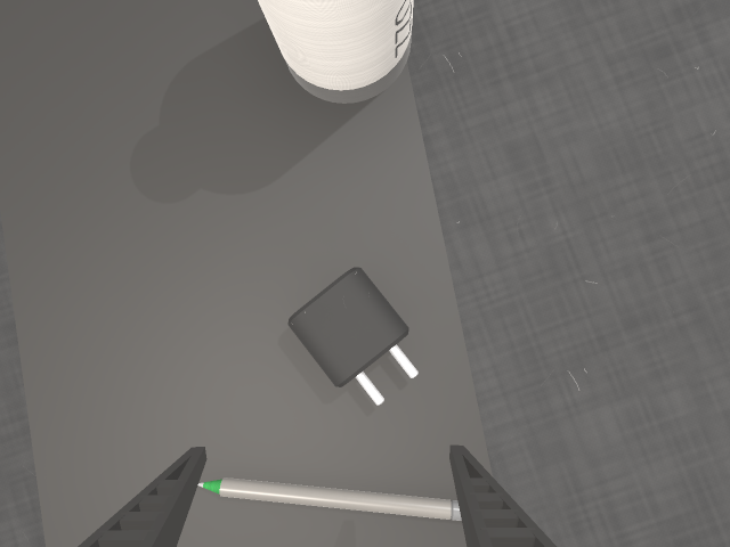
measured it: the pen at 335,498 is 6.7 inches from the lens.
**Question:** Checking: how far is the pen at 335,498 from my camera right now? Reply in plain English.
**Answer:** The depth is 6.7 inches.

